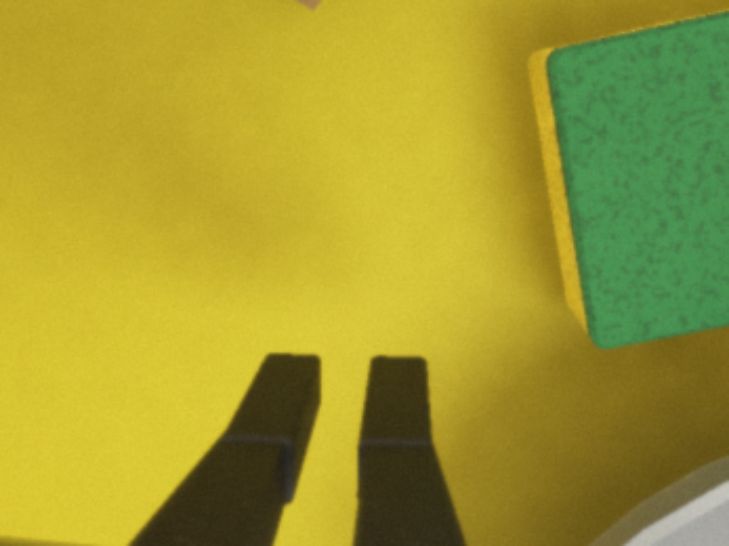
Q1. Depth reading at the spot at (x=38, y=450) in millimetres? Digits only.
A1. 194

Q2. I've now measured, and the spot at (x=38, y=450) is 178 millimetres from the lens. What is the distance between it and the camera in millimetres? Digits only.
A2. 178

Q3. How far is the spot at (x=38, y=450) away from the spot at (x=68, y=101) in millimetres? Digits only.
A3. 75

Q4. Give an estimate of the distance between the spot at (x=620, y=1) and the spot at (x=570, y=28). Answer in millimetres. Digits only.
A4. 10

